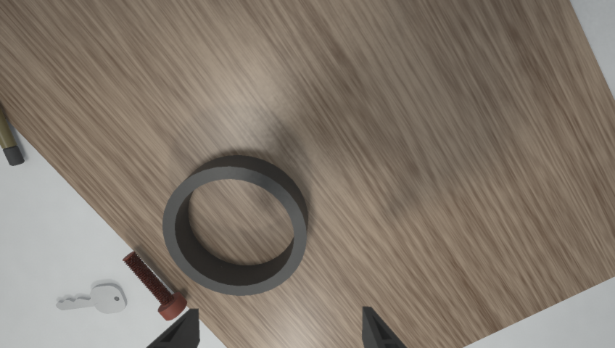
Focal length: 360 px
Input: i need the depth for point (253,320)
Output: 28 centimetres
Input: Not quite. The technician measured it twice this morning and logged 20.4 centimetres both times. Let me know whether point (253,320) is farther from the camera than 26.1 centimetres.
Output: no
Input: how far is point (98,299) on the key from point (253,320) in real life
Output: 8.7 centimetres
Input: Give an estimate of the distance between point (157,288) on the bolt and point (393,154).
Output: 13.8 centimetres
